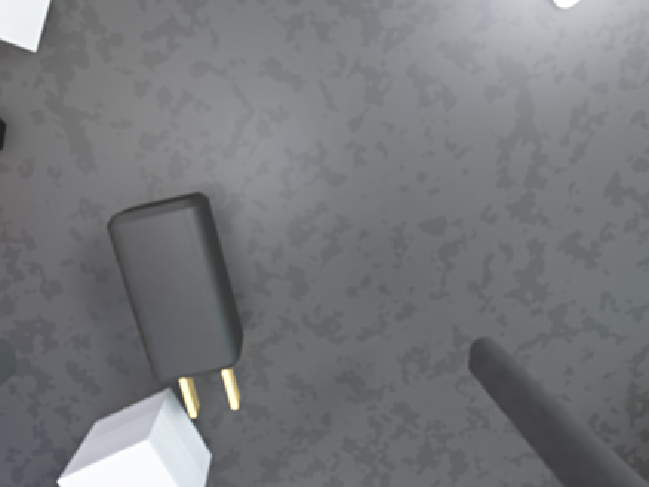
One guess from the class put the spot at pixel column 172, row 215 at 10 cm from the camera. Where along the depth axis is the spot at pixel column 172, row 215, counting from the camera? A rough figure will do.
12 cm
